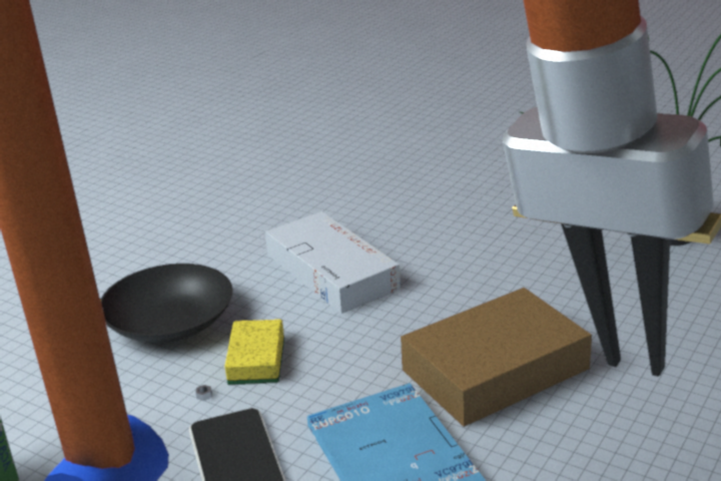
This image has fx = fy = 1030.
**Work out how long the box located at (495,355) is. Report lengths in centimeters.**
around 18.3 cm

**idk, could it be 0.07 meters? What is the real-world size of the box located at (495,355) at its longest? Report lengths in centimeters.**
It measures roughly 18.3 cm.

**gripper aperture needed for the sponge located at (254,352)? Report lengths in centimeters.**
About 6.1 cm across.

